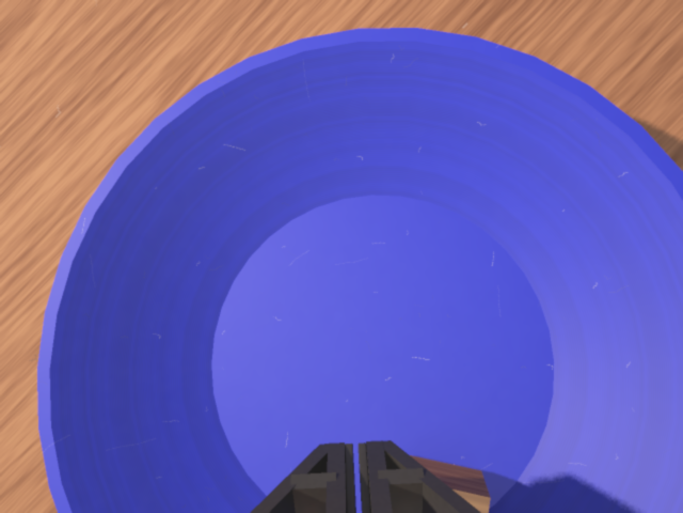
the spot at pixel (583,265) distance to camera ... 125 mm.
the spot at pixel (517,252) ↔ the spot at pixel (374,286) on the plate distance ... 34 mm.
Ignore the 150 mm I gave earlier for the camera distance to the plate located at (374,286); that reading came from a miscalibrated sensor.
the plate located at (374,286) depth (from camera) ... 137 mm.
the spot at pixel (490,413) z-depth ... 130 mm.
